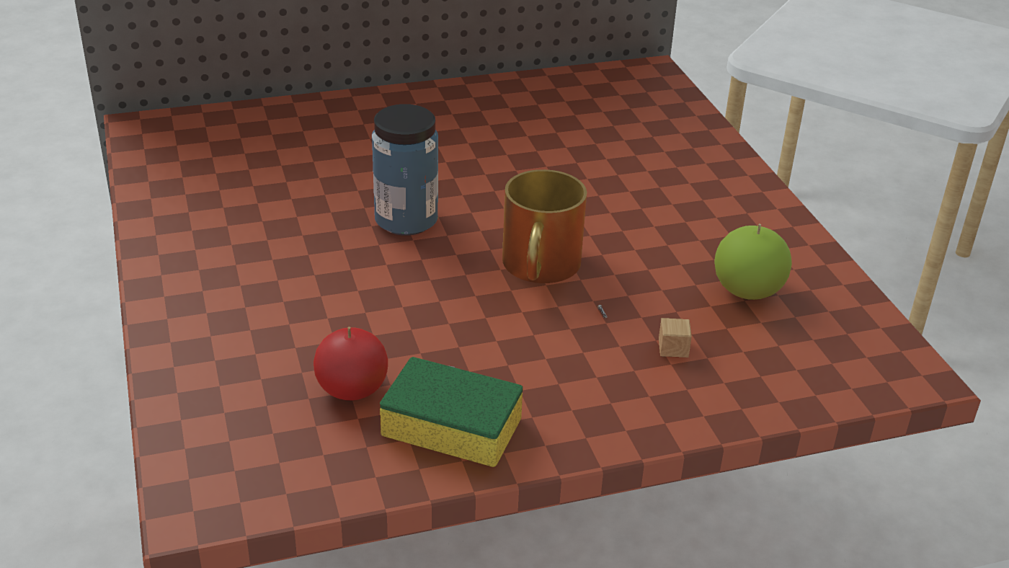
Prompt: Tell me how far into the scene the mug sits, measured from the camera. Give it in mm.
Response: 1172 mm

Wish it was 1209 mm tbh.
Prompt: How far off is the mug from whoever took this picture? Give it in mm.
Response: 1172 mm

